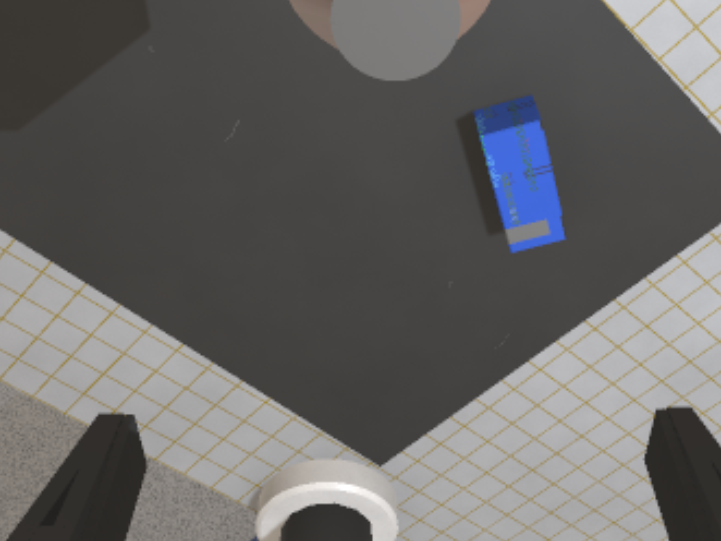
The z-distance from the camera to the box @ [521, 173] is 0.377 m.
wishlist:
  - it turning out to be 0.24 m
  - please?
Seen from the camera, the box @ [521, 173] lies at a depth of 0.377 m.
